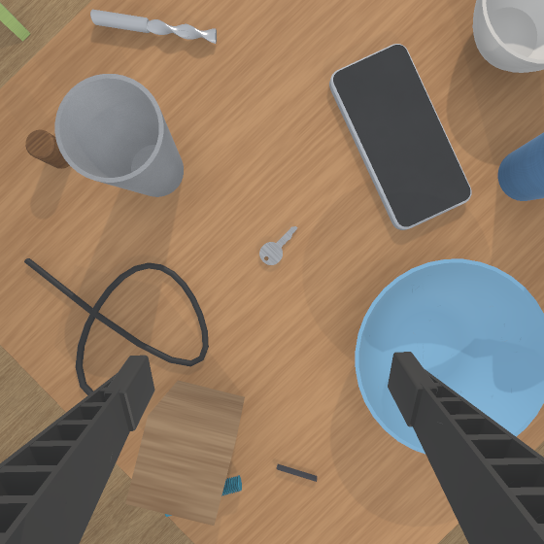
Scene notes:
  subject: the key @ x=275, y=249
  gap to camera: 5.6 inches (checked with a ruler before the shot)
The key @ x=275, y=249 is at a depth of 5.6 inches.
